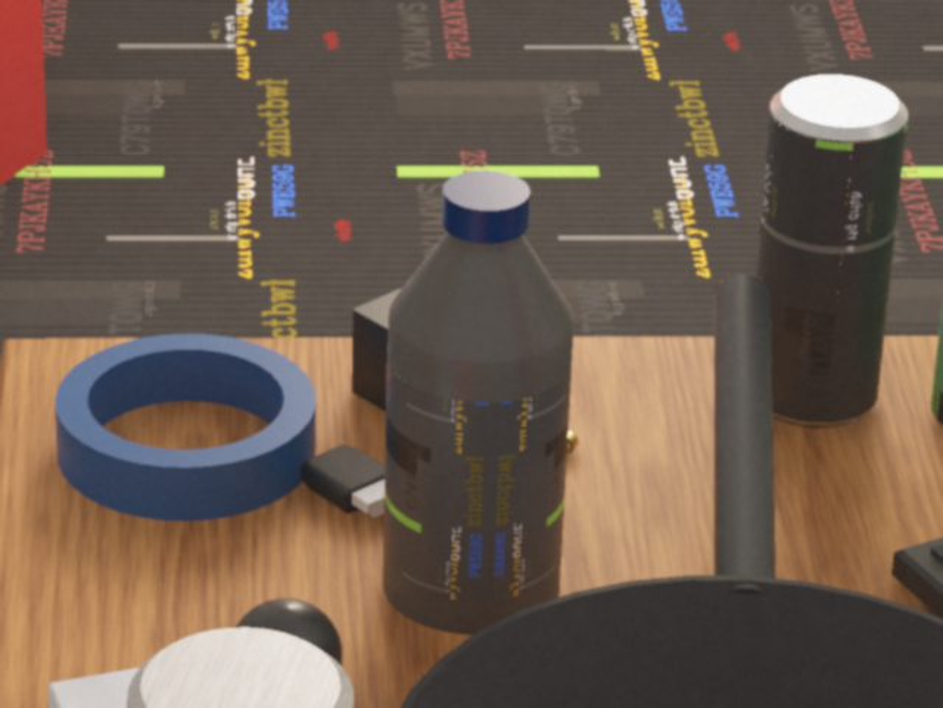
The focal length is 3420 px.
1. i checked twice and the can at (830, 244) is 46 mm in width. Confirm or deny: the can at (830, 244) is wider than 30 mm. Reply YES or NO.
YES
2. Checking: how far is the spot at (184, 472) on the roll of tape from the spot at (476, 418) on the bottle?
approximately 130 mm
